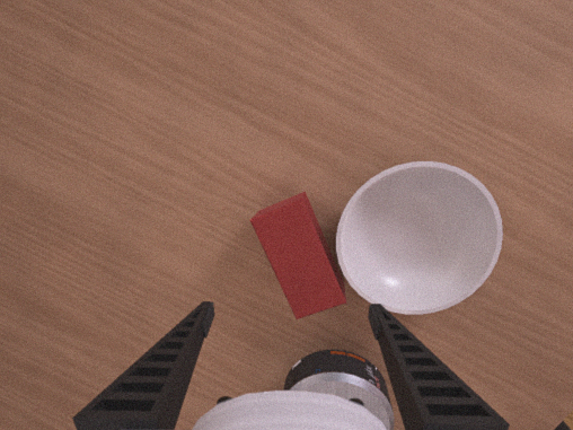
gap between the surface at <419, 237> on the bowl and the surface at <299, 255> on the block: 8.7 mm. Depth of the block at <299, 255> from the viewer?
About 20.8 cm.

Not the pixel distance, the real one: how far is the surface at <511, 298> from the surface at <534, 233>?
About 5 cm.

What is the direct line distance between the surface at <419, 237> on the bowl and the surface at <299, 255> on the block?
Roughly 8.7 cm. The 8.7 mm figure must have the wrong number or unit.

